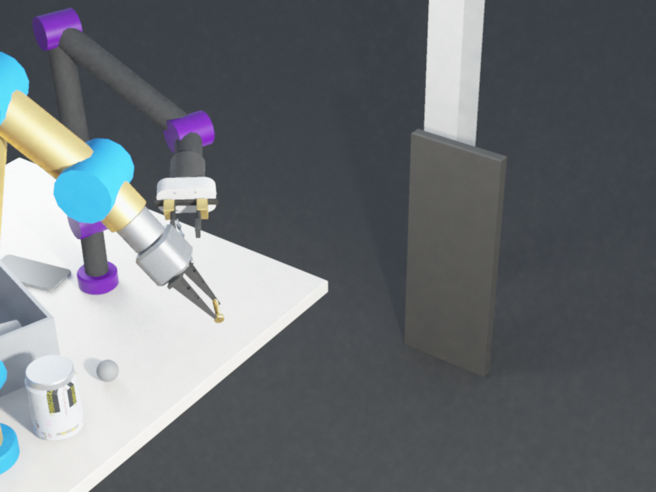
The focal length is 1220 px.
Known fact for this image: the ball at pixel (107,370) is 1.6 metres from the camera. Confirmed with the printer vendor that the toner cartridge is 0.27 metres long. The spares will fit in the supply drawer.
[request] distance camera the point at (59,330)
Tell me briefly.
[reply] The point at (59,330) is at a depth of 1.71 metres.
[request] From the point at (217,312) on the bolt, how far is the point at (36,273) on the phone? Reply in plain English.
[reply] Straight-line distance, the point at (217,312) on the bolt to the point at (36,273) on the phone: 0.62 metres.
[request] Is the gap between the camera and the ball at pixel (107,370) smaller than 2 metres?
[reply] yes
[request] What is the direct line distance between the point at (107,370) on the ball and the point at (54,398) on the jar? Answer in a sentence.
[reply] Taking depth into account, the point at (107,370) on the ball and the point at (54,398) on the jar are 0.13 metres apart.
